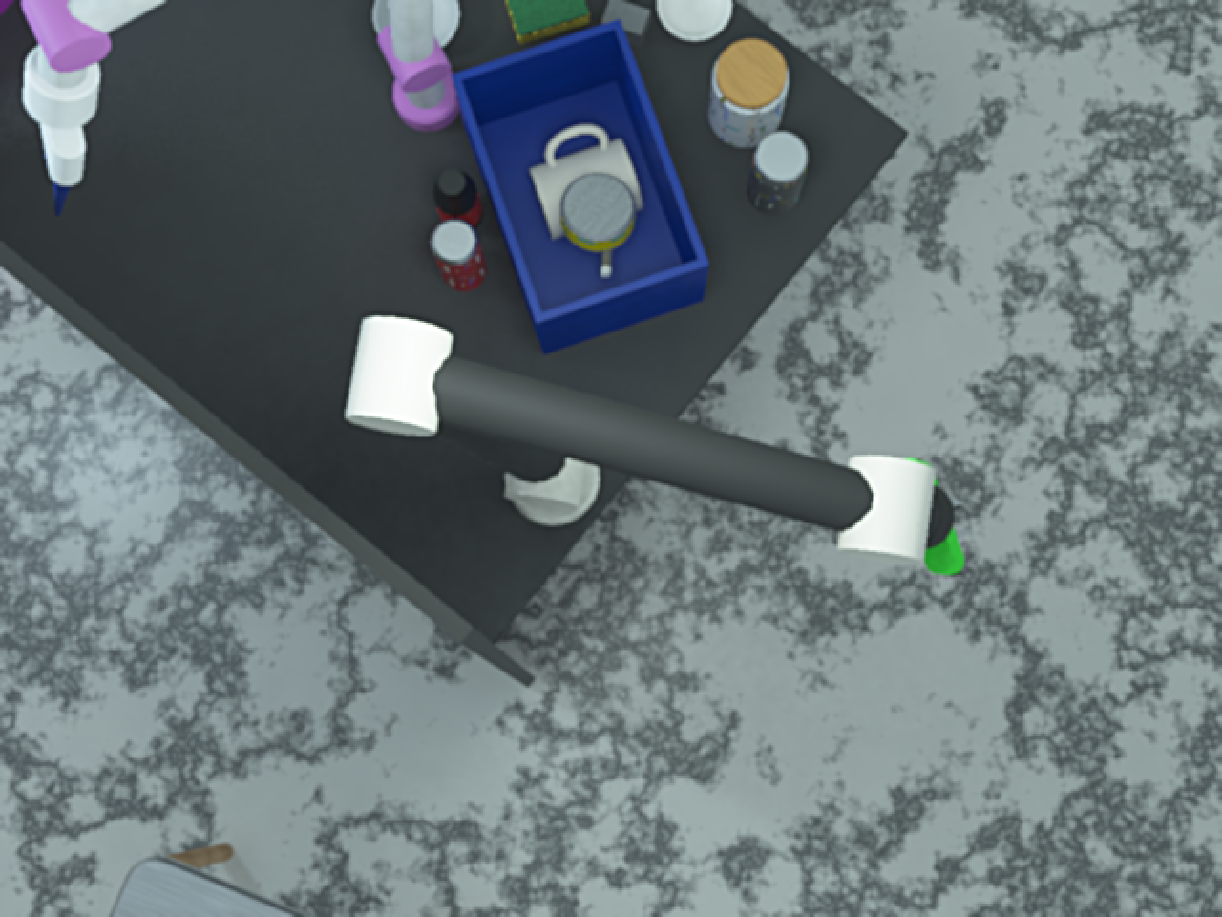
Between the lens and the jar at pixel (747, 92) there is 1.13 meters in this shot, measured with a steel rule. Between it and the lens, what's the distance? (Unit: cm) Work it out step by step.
Distance ~ 113.0 cm (given)
No estimate is needed, so the answer is 113.0 cm.
